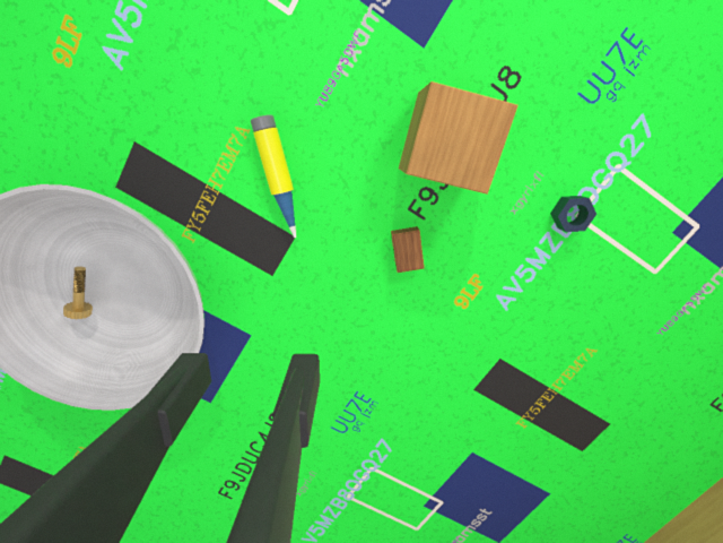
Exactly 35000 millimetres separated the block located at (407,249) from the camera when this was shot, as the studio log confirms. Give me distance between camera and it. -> It looks closer to 296 millimetres, so I'd double-check that 35000 millimetres.
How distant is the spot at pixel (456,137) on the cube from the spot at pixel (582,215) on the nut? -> 137 millimetres
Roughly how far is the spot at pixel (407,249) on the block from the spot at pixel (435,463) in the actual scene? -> 233 millimetres
